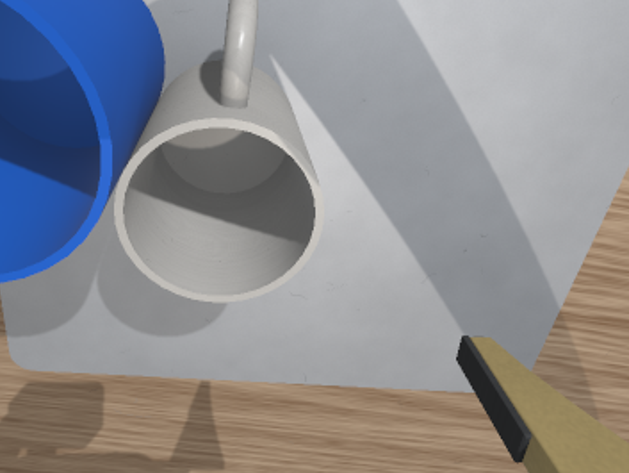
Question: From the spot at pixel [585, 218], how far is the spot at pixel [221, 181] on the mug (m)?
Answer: 0.203

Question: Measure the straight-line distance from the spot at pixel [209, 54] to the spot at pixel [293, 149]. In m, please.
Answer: 0.094

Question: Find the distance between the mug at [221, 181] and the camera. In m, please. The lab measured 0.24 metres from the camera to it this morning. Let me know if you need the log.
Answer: 0.24

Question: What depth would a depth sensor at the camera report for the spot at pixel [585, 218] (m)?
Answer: 0.289

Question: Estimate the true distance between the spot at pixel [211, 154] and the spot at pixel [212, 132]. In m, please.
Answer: 0.011

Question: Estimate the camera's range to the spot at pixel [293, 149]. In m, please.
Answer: 0.149

